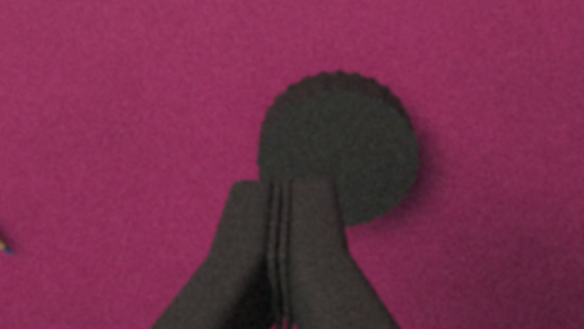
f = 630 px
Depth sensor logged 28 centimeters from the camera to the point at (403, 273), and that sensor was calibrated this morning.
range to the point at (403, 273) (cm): 28
